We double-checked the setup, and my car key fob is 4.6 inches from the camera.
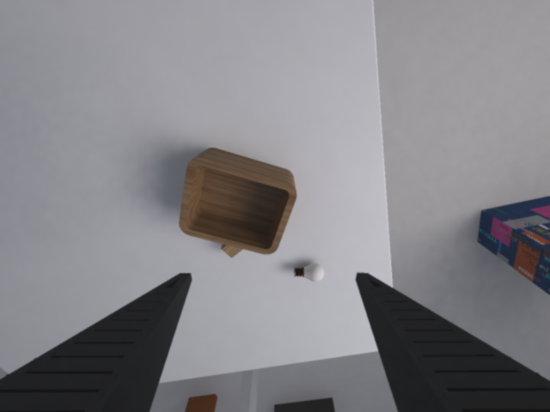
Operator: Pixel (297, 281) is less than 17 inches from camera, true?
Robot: yep
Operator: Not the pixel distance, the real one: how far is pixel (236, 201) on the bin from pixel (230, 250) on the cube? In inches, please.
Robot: 2.7 inches
